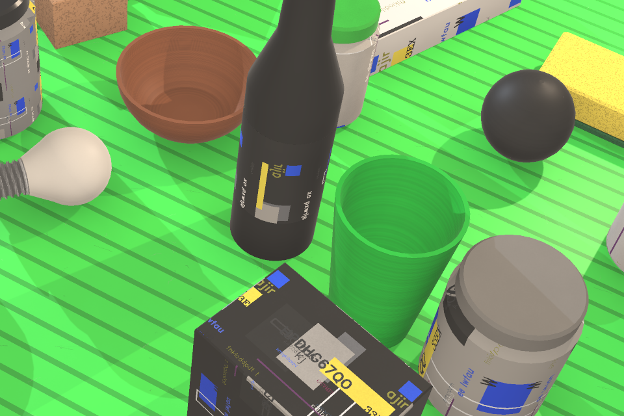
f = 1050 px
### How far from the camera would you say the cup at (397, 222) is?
Around 26.9 inches

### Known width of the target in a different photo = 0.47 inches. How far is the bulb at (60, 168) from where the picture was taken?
Around 27.4 inches

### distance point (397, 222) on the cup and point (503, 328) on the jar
Around 5 inches

